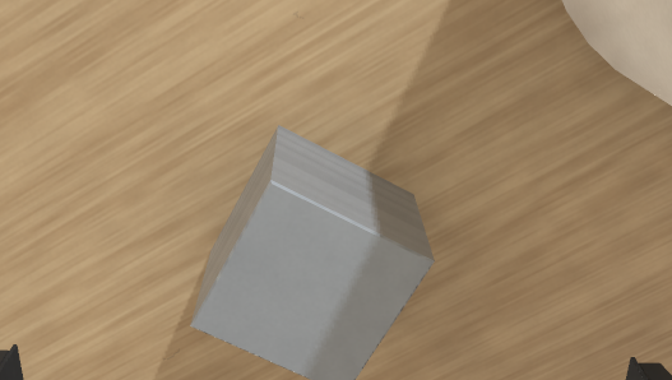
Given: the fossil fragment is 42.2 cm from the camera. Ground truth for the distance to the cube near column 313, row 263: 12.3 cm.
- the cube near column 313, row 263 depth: 12.3 cm
